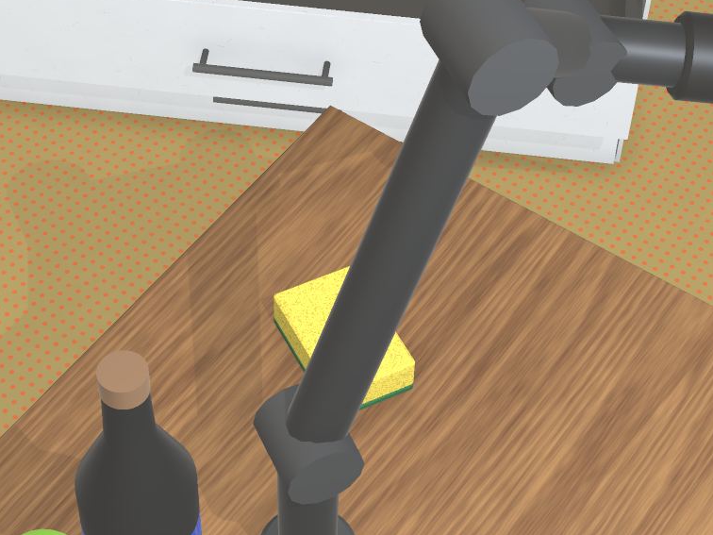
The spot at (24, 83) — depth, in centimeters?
251.5 centimetres

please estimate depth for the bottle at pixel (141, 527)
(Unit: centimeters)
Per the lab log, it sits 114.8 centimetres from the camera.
114.8 centimetres

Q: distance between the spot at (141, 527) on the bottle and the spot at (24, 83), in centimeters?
145.8 centimetres

